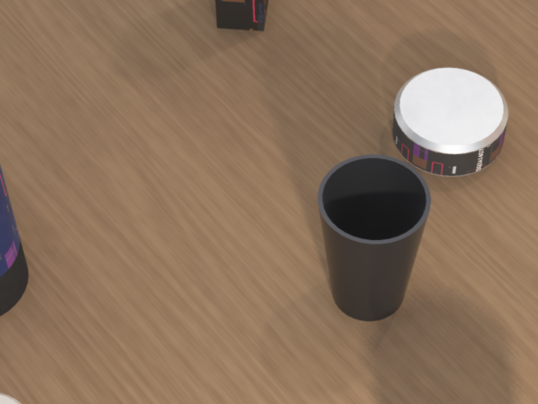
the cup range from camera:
0.975 m.
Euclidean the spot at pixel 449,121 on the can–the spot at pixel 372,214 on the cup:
0.117 m.
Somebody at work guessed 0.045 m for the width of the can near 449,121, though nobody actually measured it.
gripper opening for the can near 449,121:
0.084 m.
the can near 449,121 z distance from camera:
1.048 m.
